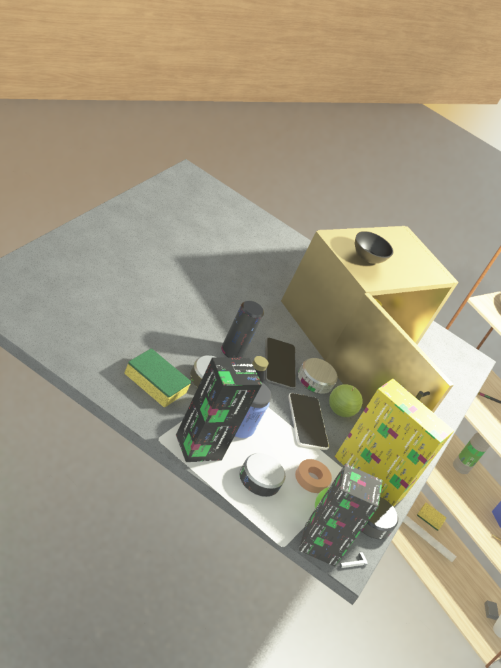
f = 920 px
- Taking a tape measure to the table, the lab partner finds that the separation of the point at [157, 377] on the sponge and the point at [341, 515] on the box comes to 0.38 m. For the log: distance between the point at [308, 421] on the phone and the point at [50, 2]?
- Straight line: 2.25 m.
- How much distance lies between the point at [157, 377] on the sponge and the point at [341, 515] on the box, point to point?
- It comes to 0.38 m.
